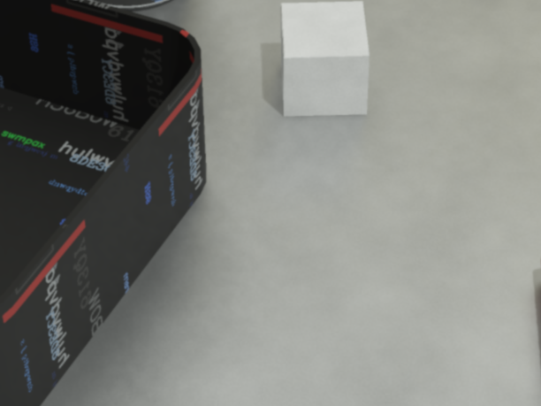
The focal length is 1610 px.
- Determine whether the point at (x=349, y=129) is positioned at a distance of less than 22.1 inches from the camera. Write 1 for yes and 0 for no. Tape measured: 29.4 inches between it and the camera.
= 0
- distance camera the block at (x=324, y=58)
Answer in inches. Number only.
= 28.8
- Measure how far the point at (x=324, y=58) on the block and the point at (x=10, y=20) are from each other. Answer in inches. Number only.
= 5.7
